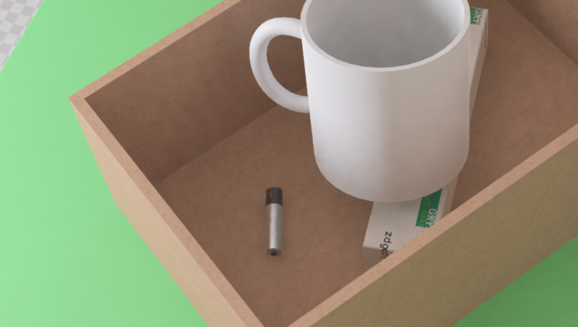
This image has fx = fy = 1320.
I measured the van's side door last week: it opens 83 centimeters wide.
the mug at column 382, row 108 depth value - 70.5 centimeters
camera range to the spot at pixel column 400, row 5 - 76.6 centimeters
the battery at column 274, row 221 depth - 81.4 centimeters
